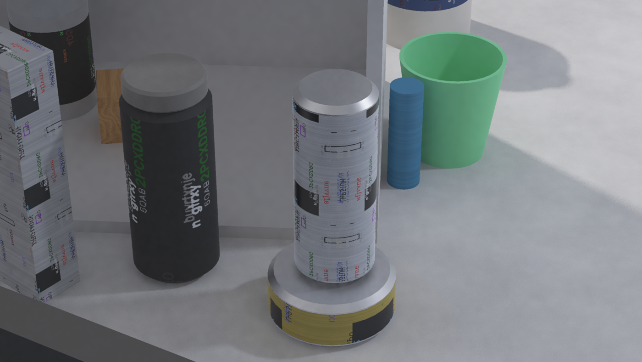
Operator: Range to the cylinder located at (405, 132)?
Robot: 104 cm
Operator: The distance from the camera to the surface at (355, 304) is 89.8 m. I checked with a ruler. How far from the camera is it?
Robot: It looks closer to 89.8 cm, so I'd double-check that 89.8 m.
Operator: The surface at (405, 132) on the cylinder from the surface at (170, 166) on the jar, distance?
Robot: 20.7 cm
